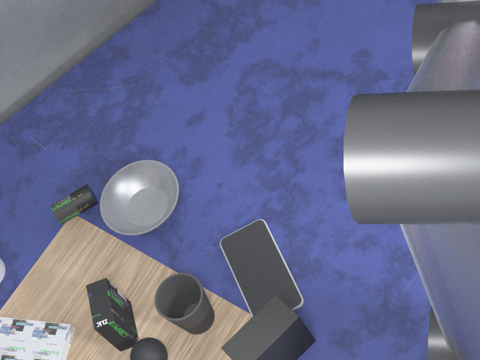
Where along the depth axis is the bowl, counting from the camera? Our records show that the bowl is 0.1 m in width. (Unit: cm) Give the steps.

Actual span ≈ 10.0 cm (from the question)
Opposite edges: (110, 227), (169, 168)
Apparent span = √((169 - 110)² + (227 - 168)²) = 83 px
Focal length ≈ 990 px
Distance = focal length · actual span / apparent span = 990 · 10.0 / 83 = 119.3 cm
